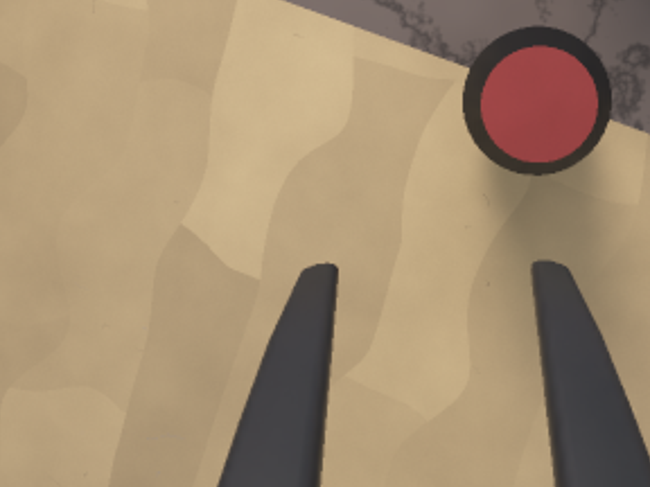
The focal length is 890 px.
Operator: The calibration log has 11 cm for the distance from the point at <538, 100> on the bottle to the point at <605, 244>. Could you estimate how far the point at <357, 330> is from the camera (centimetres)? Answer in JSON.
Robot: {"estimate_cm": 28.9}
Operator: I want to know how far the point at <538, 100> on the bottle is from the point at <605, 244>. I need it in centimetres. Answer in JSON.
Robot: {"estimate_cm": 11}
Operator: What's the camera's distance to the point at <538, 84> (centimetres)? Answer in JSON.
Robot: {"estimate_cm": 16.9}
